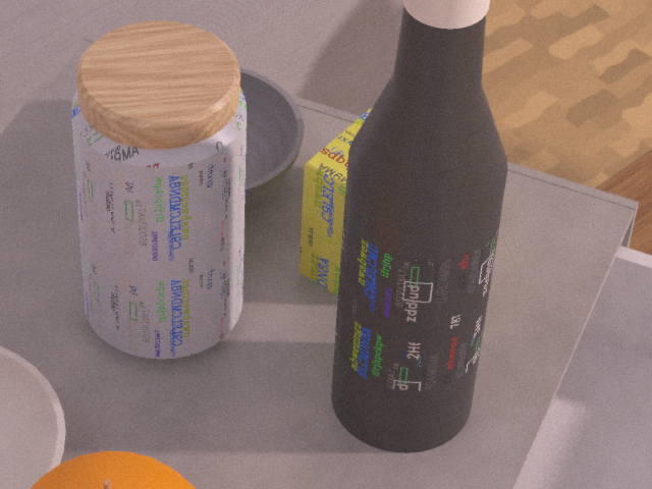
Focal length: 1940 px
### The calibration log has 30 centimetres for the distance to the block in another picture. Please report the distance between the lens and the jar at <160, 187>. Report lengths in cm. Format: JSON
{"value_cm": 75.6}

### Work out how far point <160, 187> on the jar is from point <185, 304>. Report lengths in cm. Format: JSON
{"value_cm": 6.9}

